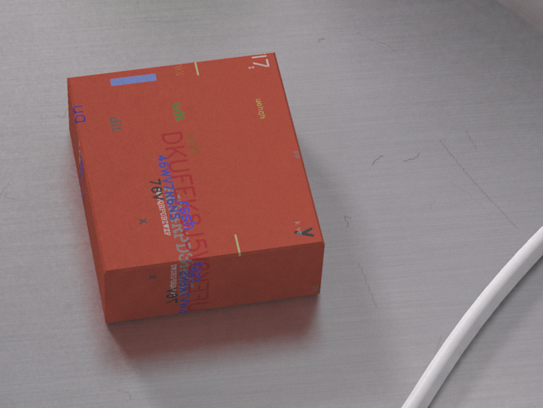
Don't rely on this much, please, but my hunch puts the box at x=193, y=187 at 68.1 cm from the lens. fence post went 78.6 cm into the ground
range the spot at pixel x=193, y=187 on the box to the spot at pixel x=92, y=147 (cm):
3.7
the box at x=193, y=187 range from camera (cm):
77
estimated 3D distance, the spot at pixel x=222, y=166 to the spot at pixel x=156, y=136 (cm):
2.5
